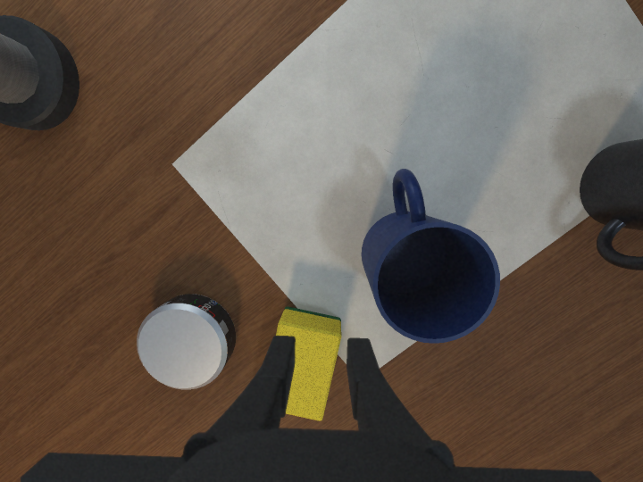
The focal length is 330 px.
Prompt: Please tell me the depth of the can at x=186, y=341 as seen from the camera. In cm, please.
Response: 29.7 cm

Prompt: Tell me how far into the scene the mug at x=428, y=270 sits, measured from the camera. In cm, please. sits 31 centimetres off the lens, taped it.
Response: 31 cm

